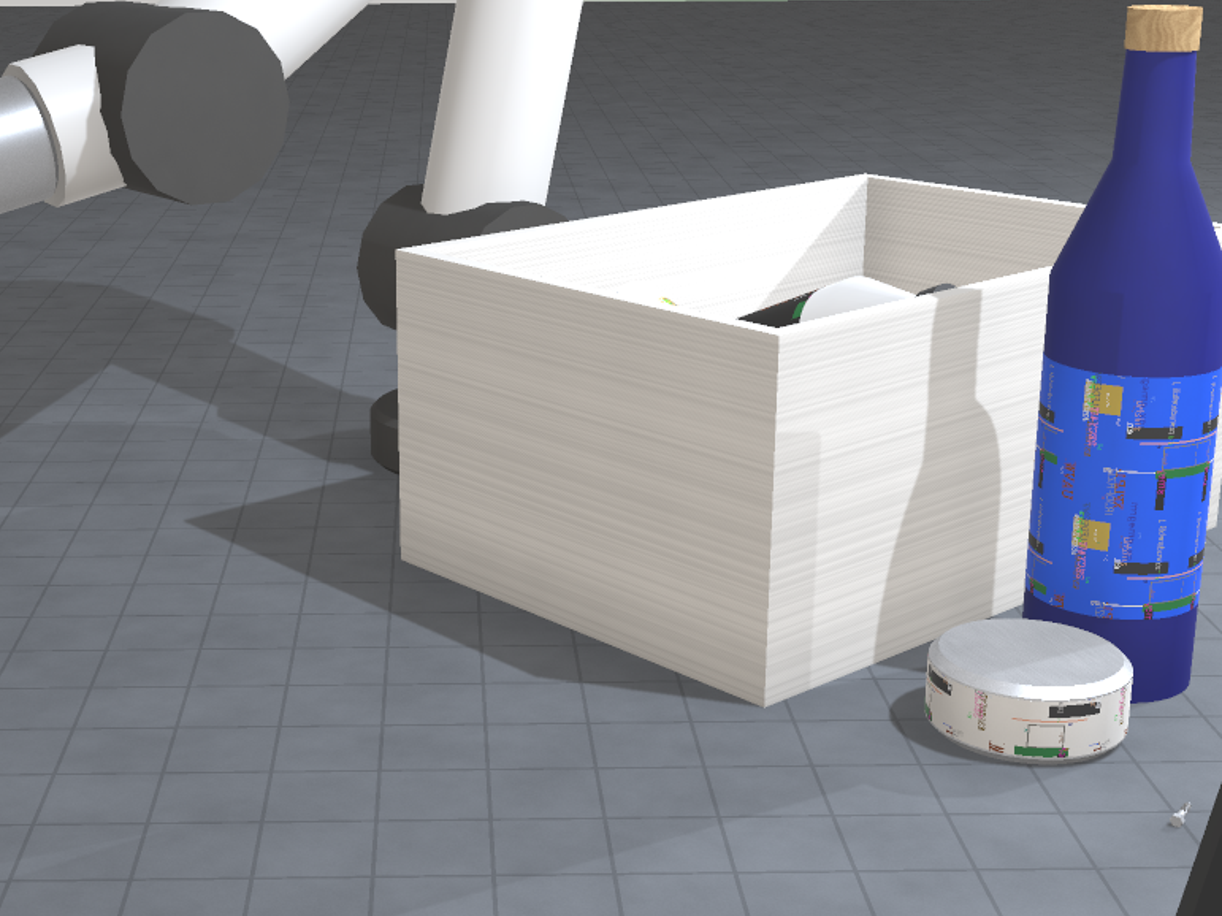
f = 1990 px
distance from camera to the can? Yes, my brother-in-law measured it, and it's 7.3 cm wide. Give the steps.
Physical size: about 7.3 cm (given)
Opposite edges: (925, 682), (1129, 699)
Size in the image = sqrt((1129 - 925)^2 + (699 - 682)^2) = 205 px
Distance = focal length * physical size / size in the image = 1990 * 7.3 / 205 = 70.9 cm
